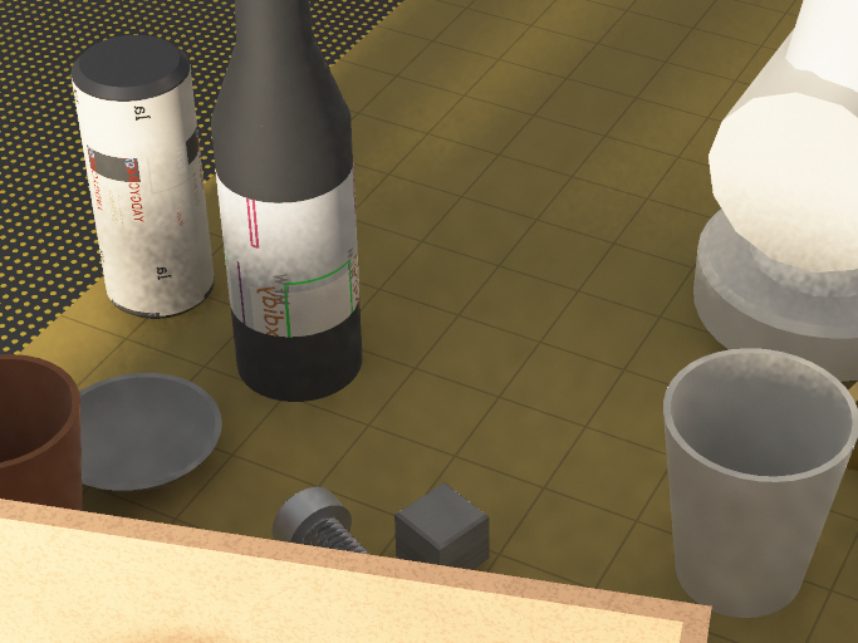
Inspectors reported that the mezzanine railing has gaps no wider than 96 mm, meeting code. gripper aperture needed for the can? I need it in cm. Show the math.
Distance ≈ 84.4 cm
Endpoints: (90, 185), (201, 167)
Apparent size = √((201 − 90)² + (185 − 167)²) = 112 px
Focal length ≈ 1800 px
Real size = distance × apparent size ÷ focal length = 84.4 × 112 ÷ 1800 = 5.3 cm
